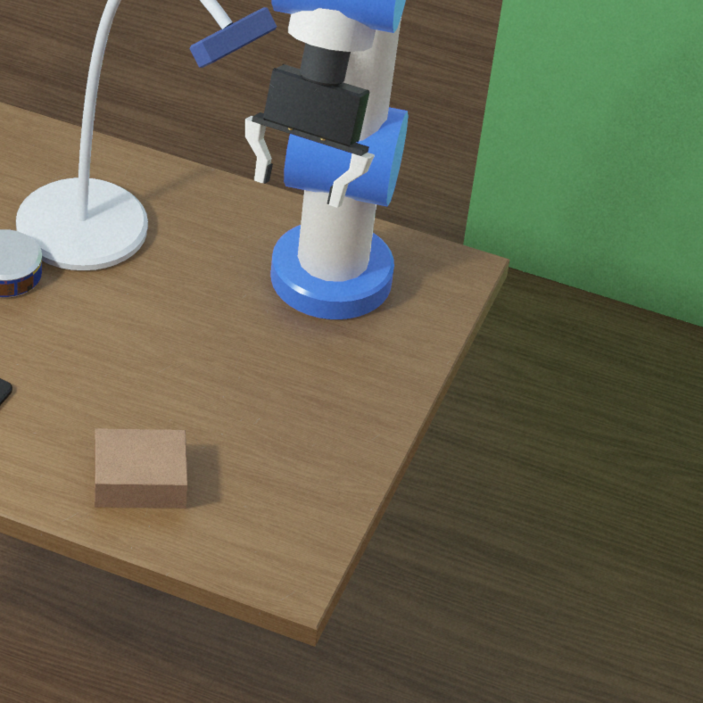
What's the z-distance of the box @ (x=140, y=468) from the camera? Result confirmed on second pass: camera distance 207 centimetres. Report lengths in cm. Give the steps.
Distance = 207.0 cm (your figure)
So the depth is 207.0 cm.
